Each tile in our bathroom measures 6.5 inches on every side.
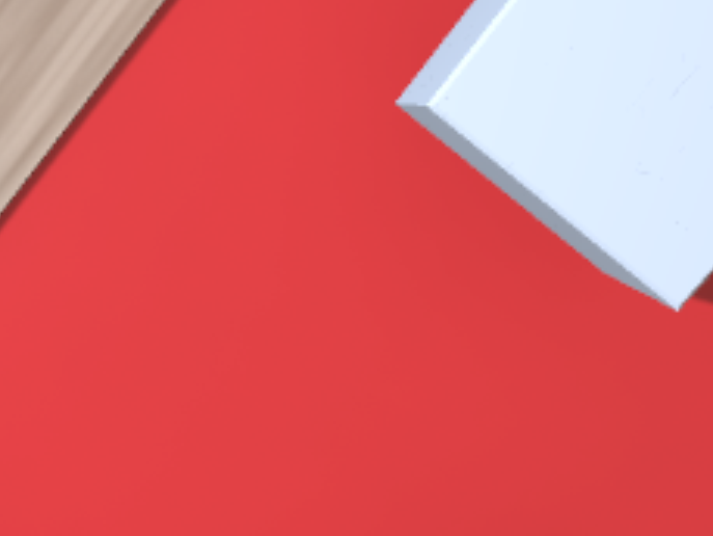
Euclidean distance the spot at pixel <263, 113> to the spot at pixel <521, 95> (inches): 2.1
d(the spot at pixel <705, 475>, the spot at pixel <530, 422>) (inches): 1.5
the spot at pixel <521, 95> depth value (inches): 6.4
